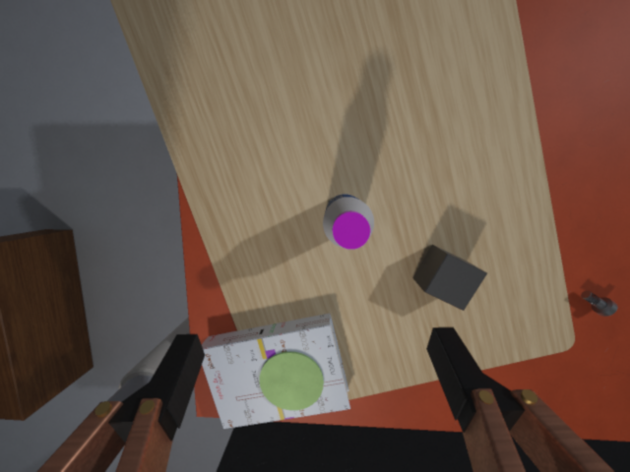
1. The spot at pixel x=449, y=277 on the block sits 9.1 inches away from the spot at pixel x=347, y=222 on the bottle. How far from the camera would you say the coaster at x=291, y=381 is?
20.1 inches
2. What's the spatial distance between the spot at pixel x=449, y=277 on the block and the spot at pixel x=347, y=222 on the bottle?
9.1 inches
